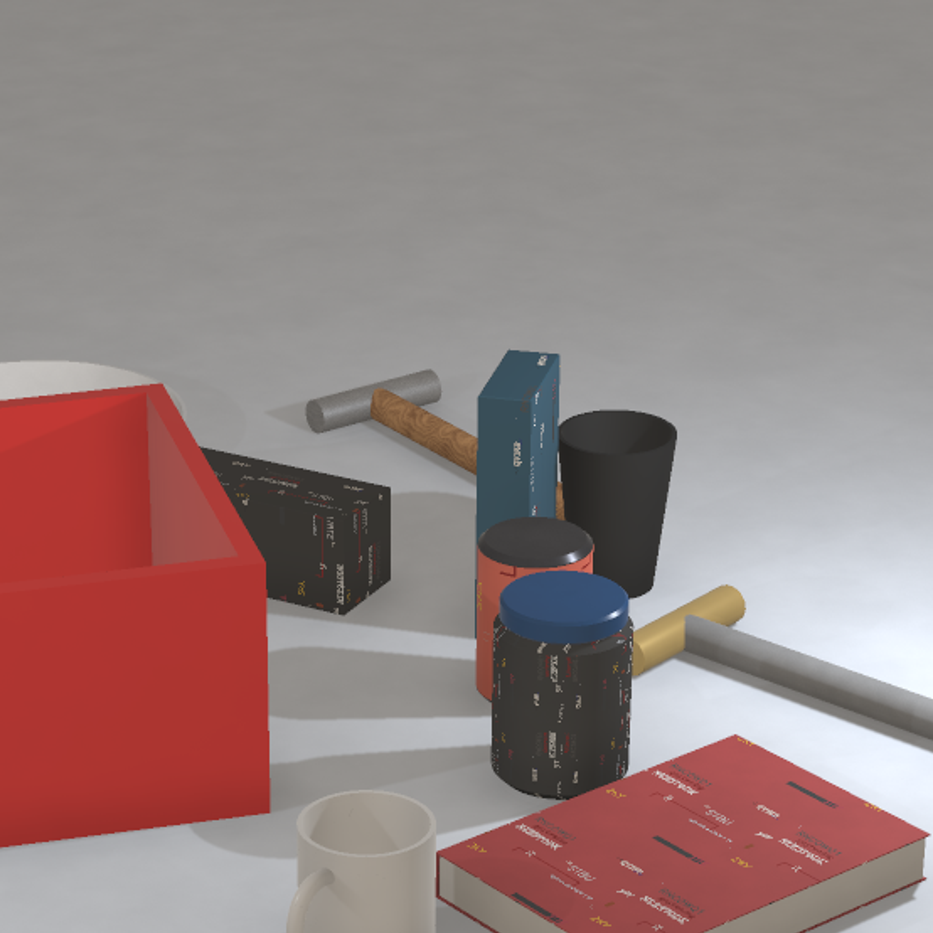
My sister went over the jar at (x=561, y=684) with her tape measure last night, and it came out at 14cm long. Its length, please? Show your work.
Real size ≈ 14.0 cm (as stated)
Answer: 14.0 cm
